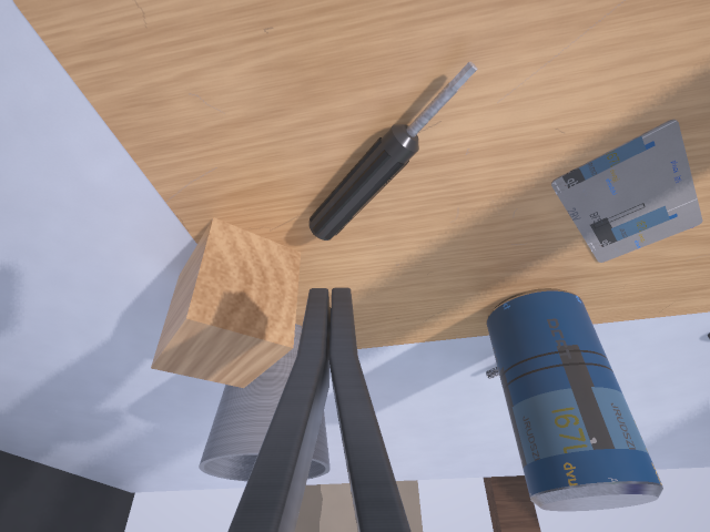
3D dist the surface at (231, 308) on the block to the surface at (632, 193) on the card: 8 inches
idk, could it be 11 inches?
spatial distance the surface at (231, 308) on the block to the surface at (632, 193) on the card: 8 inches
